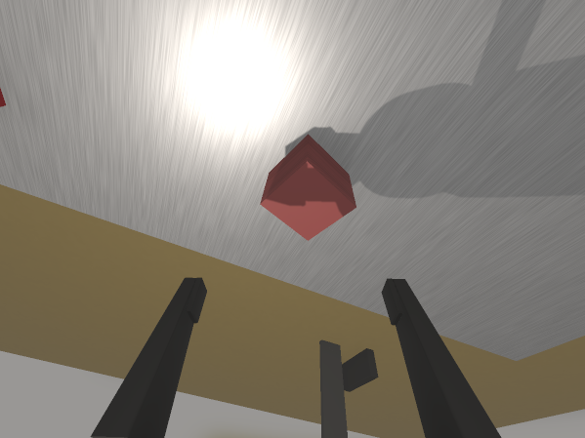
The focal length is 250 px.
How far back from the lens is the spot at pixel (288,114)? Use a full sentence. The distance between the lens and the spot at pixel (288,114) is 18.6 cm.
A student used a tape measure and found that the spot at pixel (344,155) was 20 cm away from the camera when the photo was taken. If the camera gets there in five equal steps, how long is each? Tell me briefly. Going by the figure you gave, it's 4 cm.
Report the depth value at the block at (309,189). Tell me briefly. The depth of the block at (309,189) is 16.7 cm.
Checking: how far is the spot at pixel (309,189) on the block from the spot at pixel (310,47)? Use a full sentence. Between the spot at pixel (309,189) on the block and the spot at pixel (310,47), the distance is 8.8 cm.
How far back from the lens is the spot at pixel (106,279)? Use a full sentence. The distance between the lens and the spot at pixel (106,279) is 187.2 cm.
